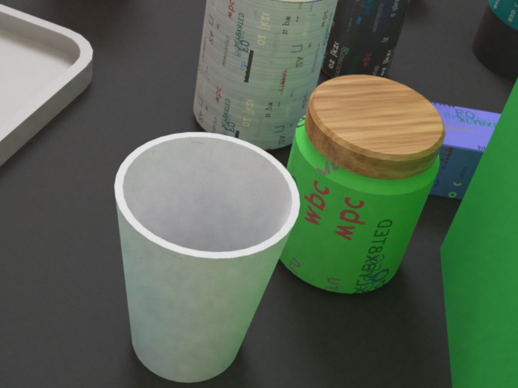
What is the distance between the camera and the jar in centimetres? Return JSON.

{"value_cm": 35}

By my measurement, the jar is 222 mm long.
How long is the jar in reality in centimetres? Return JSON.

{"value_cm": 22.2}

